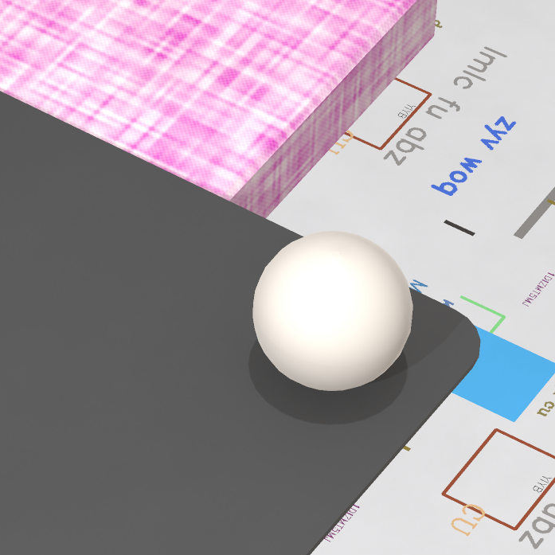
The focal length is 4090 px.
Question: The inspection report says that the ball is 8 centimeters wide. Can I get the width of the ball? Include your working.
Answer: Actual span ≈ 8.0 cm (given)
So the width is 8.0 cm.
